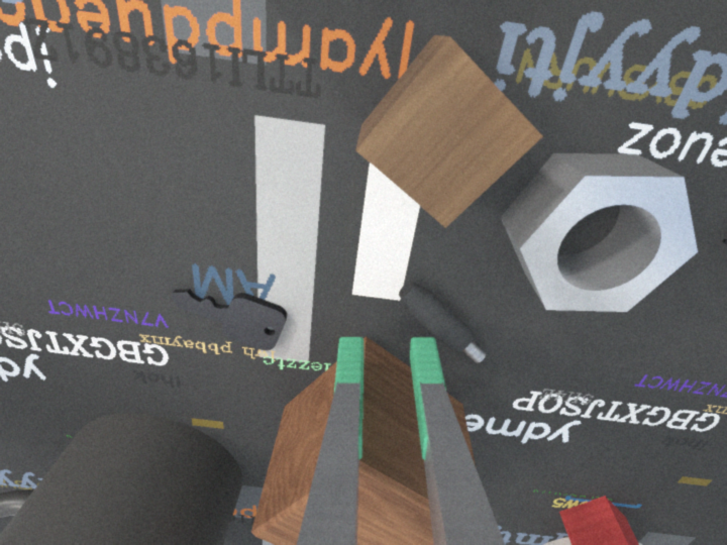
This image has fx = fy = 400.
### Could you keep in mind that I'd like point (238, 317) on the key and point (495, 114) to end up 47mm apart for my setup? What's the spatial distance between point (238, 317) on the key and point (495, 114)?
104mm

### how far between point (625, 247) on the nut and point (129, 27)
144mm

